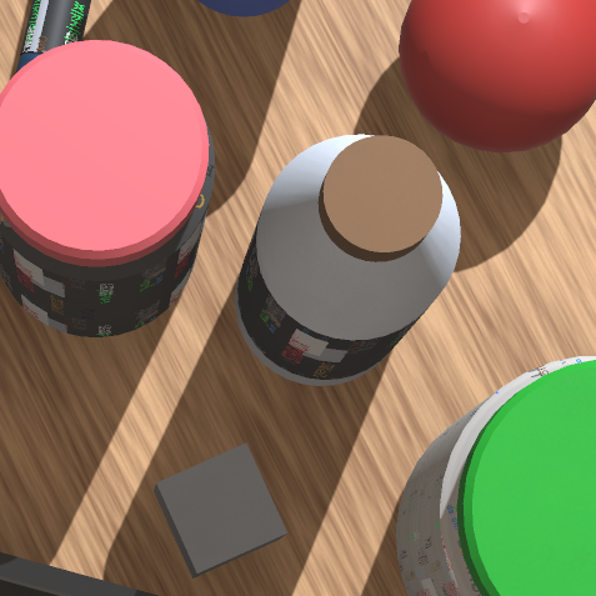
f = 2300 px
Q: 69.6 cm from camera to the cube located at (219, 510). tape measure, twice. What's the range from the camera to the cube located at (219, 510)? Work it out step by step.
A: Distance: about 69.6 cm (as stated)
No estimate is needed, so the answer is 69.6 cm.
